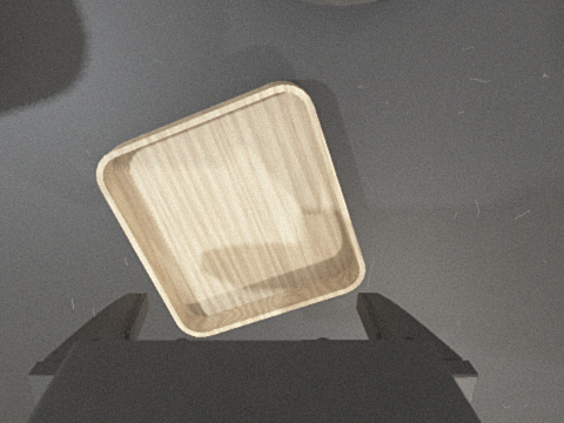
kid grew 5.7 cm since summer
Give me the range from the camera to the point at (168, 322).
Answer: about 19.6 cm
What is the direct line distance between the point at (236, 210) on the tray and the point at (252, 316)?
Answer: about 4.8 cm
